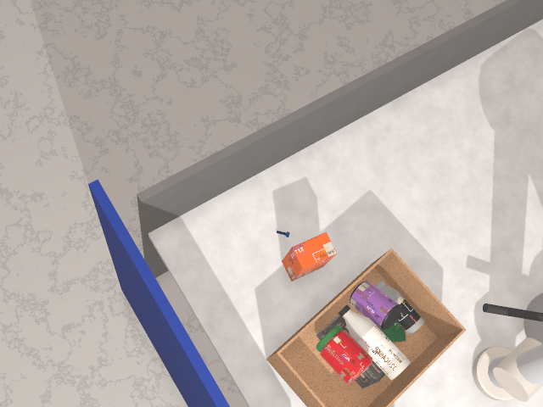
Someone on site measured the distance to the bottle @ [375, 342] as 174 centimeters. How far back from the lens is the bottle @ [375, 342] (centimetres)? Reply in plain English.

The depth is 174 centimeters.

